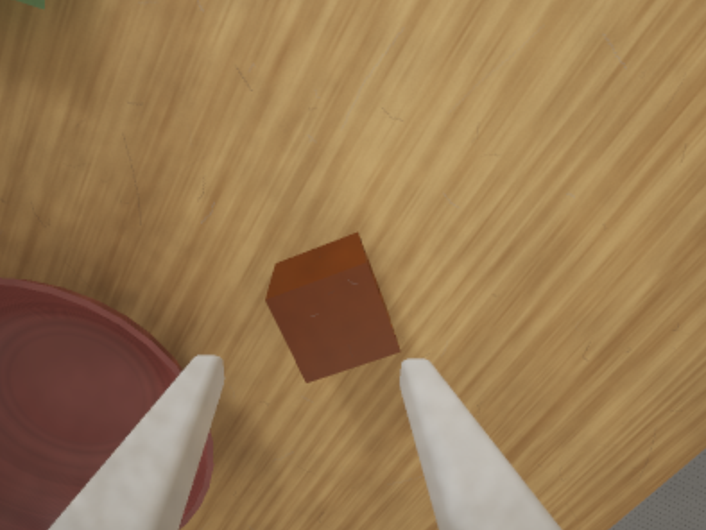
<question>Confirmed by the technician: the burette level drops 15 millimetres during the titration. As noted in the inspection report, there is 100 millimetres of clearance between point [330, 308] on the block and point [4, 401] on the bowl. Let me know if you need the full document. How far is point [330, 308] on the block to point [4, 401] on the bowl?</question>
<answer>It comes to 100 millimetres.</answer>
